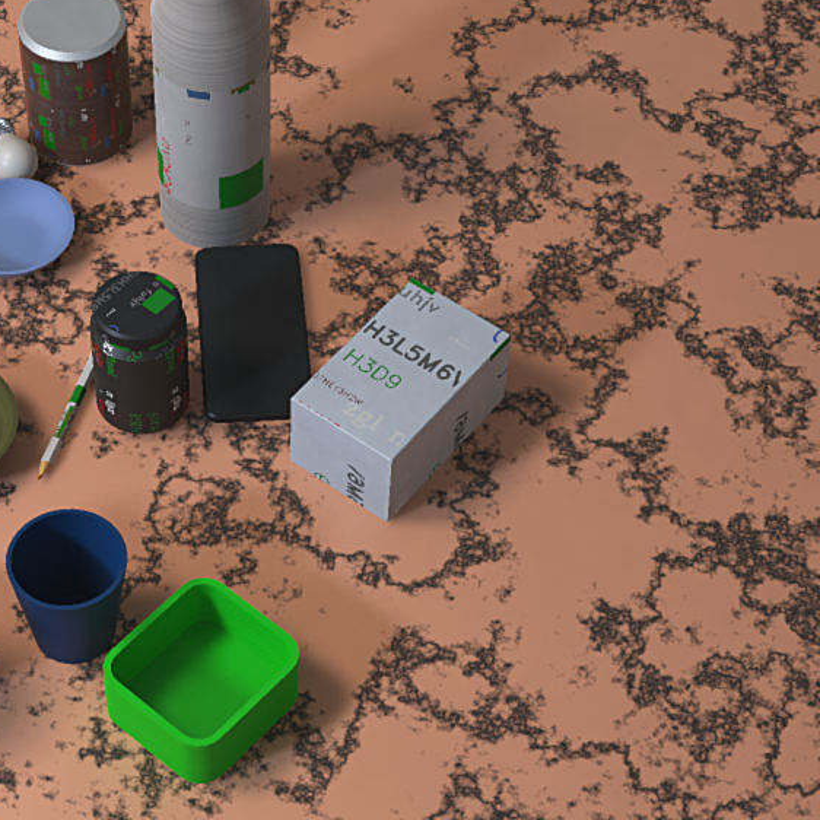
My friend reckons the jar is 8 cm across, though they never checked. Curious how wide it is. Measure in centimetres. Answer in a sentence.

That'd be about 6 cm.

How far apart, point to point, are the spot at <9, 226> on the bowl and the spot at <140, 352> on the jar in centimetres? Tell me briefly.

Just about 22 cm.

